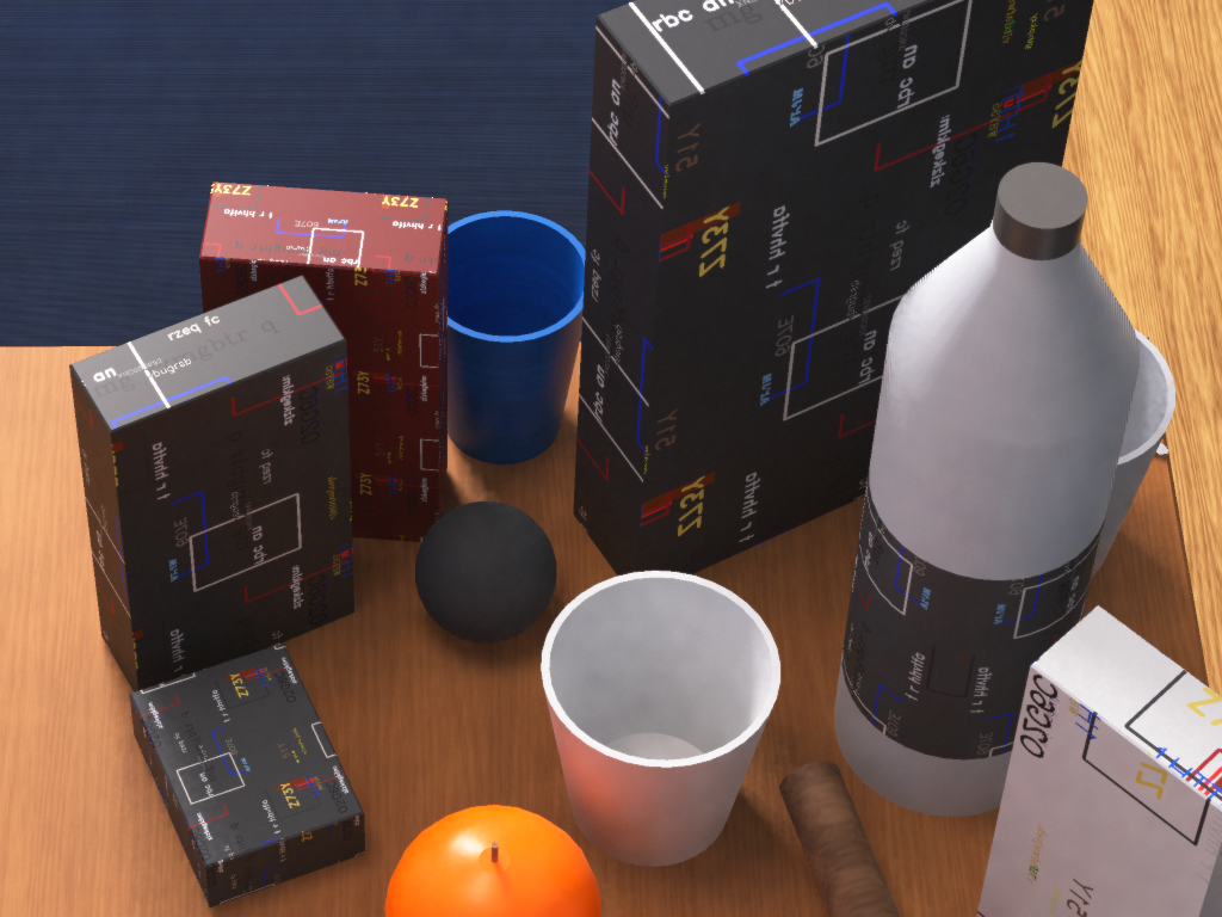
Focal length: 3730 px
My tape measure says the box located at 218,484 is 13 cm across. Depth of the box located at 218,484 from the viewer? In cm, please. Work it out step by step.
Real span = 13.0 cm, as given
Edge pixels: (85, 500), (350, 468)
Span in pixels = sqrt((350 - 85)^2 + (500 - 468)^2) = 267 px
Depth = focal length * real span / span in pixels = 3730 * 13.0 / 267 = 181.6 cm
